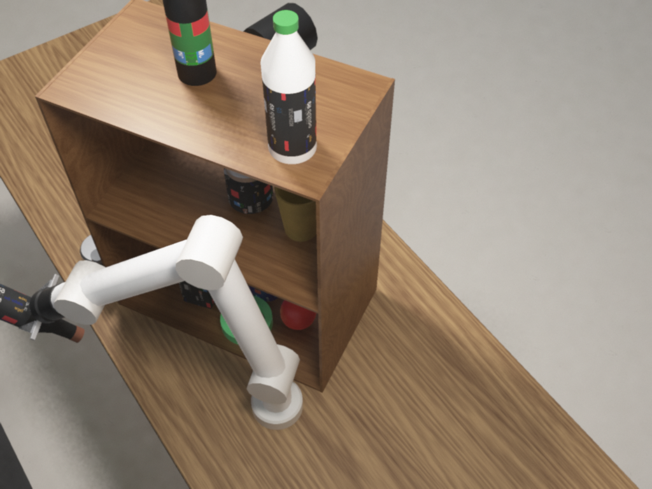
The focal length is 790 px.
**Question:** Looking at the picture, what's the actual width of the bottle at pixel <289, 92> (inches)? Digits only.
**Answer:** 2.6

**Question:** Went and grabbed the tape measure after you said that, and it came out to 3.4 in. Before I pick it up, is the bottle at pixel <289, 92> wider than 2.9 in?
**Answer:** Yes

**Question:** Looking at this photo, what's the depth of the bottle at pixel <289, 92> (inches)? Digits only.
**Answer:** 50.7

